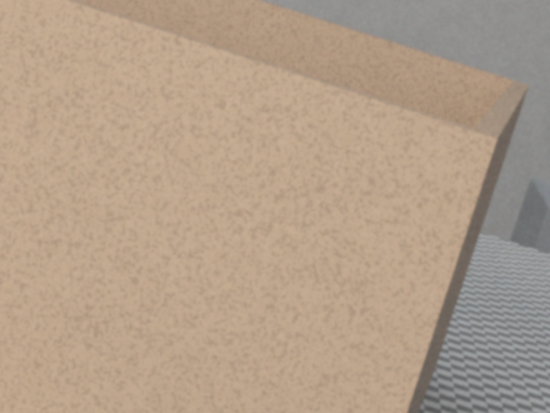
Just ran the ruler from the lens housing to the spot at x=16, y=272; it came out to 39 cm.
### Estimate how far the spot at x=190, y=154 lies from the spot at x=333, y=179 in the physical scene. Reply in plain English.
Straight-line distance, the spot at x=333, y=179 to the spot at x=190, y=154: 3.9 cm.

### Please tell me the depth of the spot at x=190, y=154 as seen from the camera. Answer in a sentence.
Measured from the camera, the spot at x=190, y=154 is 37.5 cm away.

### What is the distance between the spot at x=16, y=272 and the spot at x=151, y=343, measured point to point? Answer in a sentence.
The straight-line distance between the spot at x=16, y=272 and the spot at x=151, y=343 is 4.2 cm.

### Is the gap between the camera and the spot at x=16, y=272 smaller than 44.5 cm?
Yes

